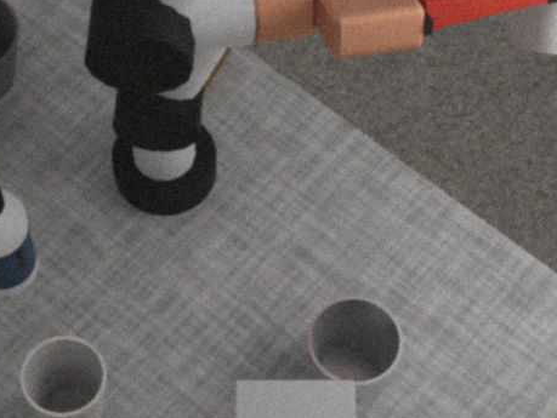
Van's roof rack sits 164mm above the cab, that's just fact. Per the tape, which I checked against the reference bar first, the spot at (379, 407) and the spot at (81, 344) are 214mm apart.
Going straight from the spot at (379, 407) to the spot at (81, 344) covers 214mm.
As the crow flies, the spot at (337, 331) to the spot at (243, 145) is 176mm.
